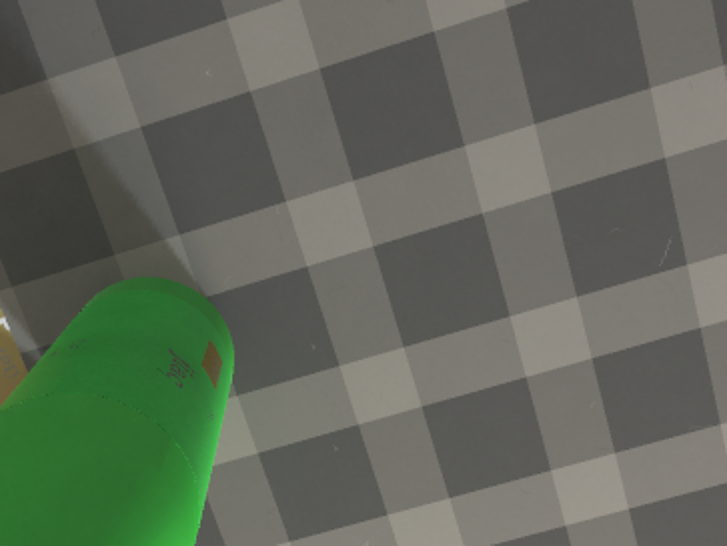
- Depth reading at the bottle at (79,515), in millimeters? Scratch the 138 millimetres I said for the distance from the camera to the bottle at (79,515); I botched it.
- 156 millimetres
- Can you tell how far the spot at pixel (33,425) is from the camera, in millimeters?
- 169 millimetres
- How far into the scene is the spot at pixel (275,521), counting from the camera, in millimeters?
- 301 millimetres
